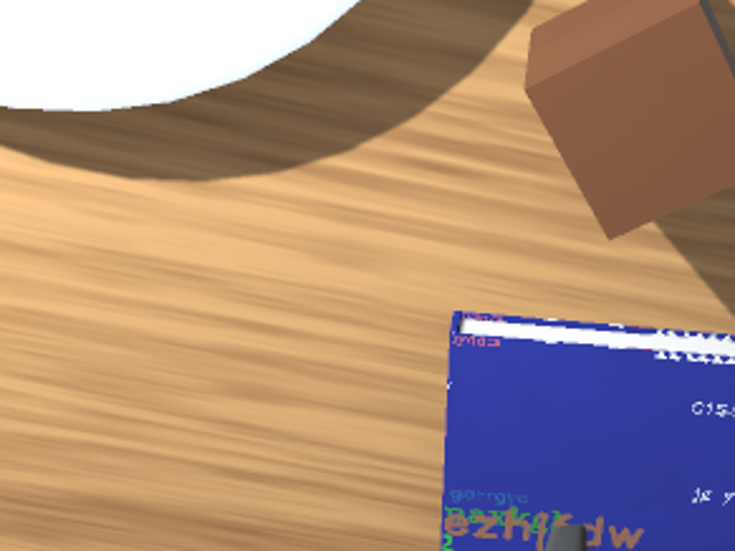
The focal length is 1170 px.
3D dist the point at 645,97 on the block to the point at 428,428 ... 147 mm
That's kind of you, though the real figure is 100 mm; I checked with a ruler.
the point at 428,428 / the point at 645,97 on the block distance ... 100 mm
